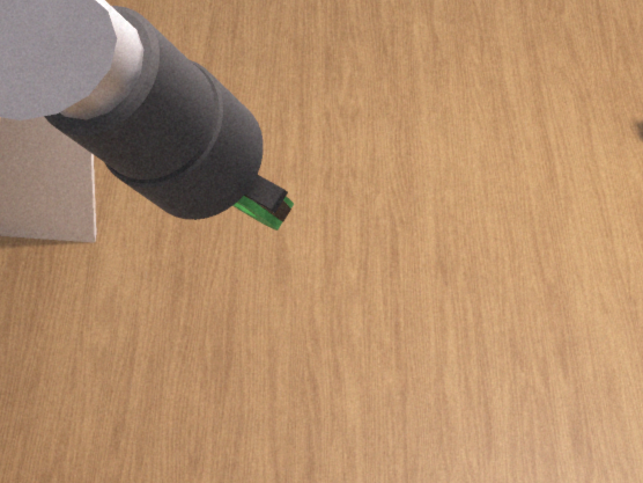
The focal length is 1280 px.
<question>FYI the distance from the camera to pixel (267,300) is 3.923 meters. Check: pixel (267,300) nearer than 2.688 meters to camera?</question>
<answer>No.</answer>
